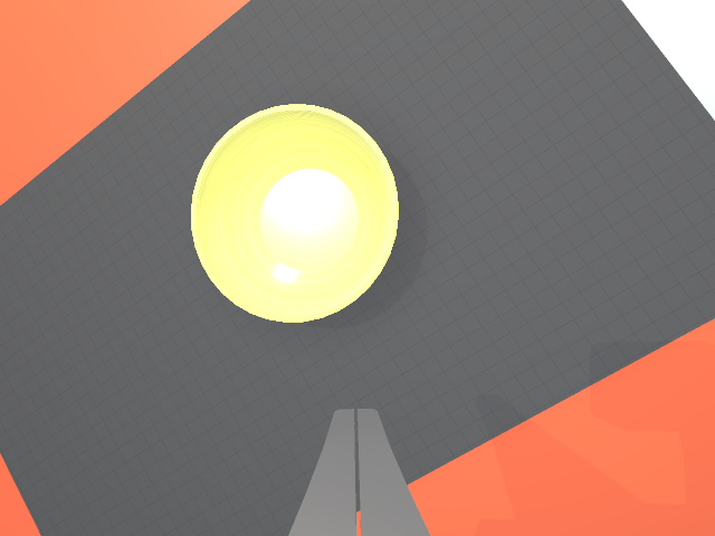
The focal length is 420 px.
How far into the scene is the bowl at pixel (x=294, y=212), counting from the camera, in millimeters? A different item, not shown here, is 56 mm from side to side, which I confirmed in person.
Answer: around 258 mm
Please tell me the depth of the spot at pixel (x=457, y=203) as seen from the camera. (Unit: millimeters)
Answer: around 243 mm
